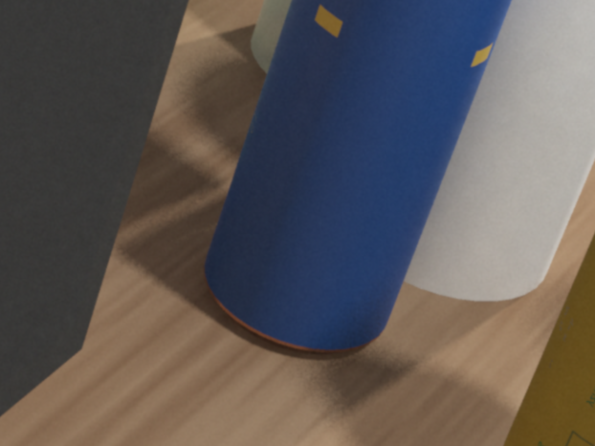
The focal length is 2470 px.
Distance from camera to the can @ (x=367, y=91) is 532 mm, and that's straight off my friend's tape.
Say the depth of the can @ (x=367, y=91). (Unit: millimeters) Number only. 532
